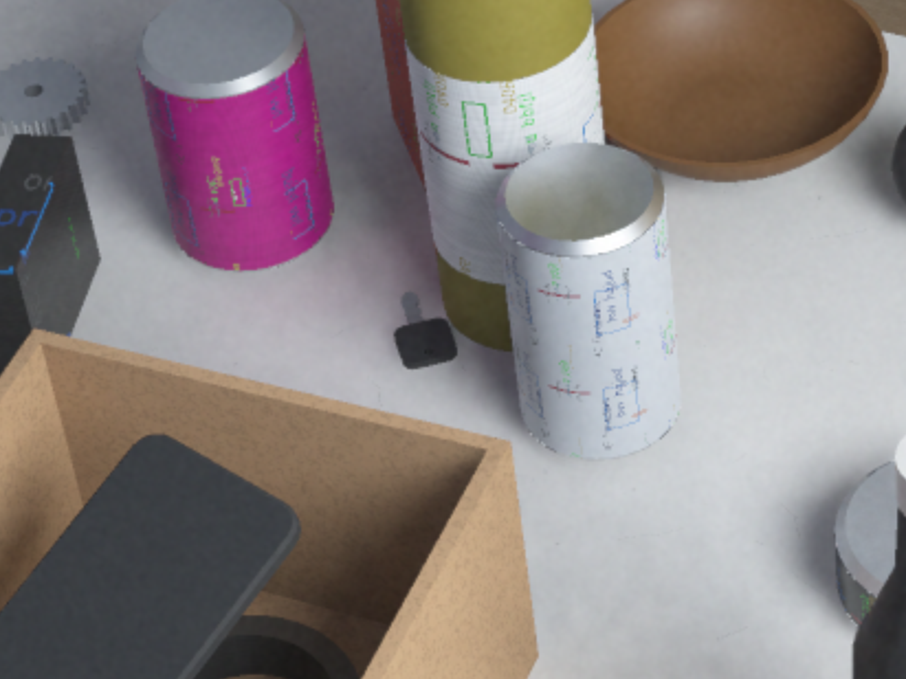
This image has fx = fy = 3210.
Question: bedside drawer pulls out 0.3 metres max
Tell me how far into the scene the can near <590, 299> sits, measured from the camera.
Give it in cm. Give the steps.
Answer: Physical size ≈ 13.2 cm
Edges: (575, 143), (603, 458)
Size in the image = √((603 - 575)² + (458 - 143)²) = 316 px
Depth = focal length × physical size / size in the image = 3210 × 13.2 / 316 = 134.1 cm
